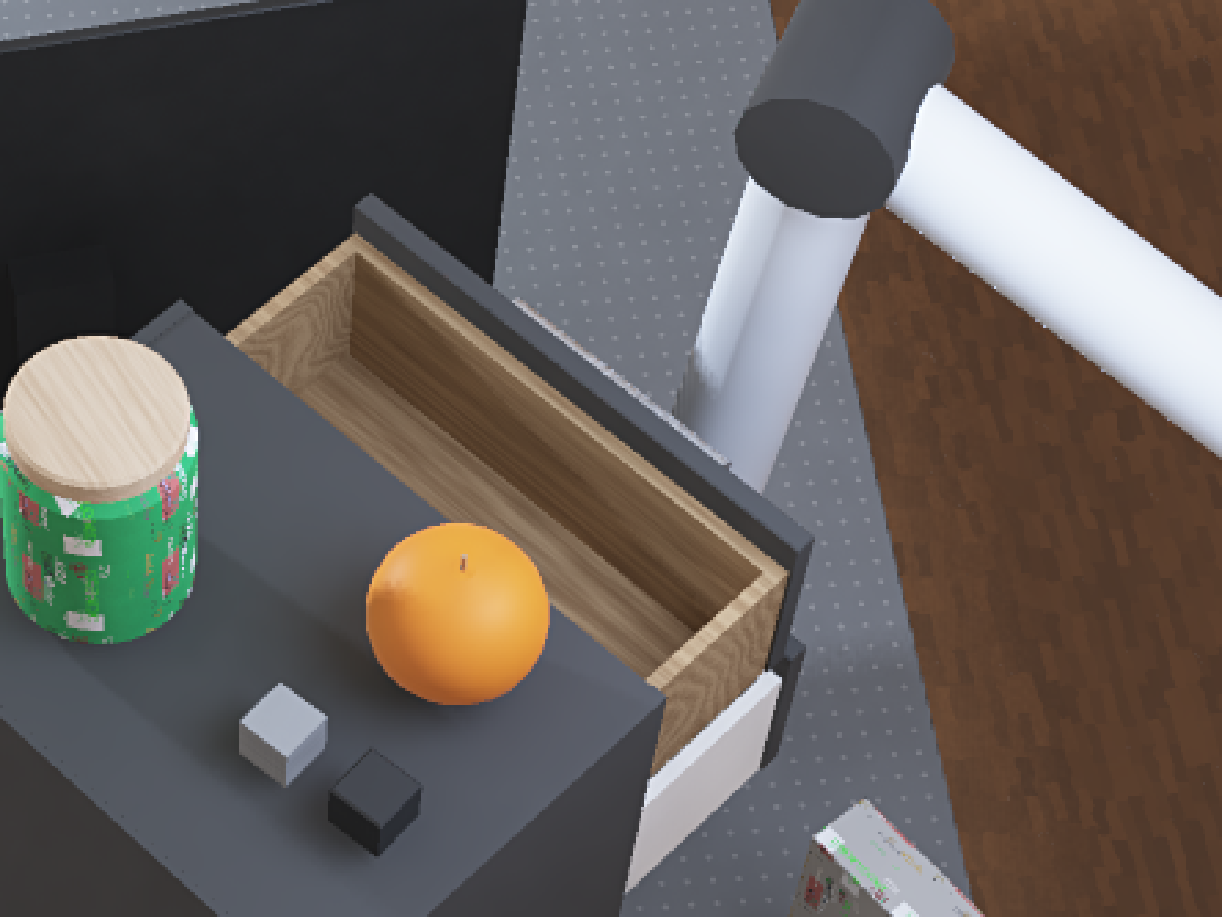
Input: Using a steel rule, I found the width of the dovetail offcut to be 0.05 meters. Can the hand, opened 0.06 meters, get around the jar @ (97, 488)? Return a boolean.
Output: false
